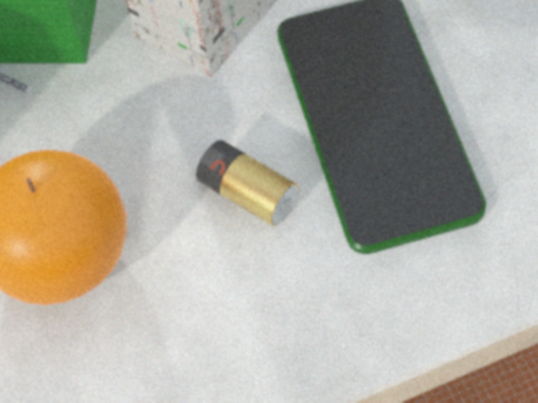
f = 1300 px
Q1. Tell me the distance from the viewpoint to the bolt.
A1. 74.5 centimeters

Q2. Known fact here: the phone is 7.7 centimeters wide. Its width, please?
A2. 7.7 centimeters

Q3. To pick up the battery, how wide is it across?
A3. 2.5 centimeters

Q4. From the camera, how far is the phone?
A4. 72.3 centimeters

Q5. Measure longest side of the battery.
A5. 5.5 centimeters

